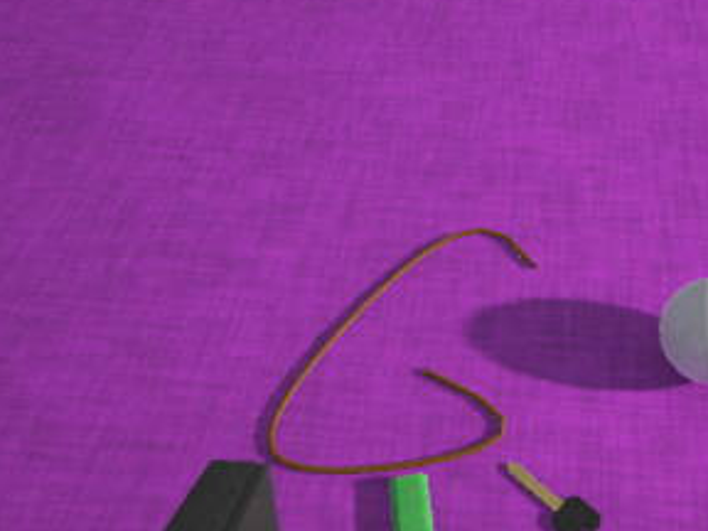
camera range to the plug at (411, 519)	36cm
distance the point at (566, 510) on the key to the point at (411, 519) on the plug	7.3cm
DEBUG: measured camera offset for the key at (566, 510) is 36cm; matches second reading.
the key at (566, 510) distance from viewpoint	36cm
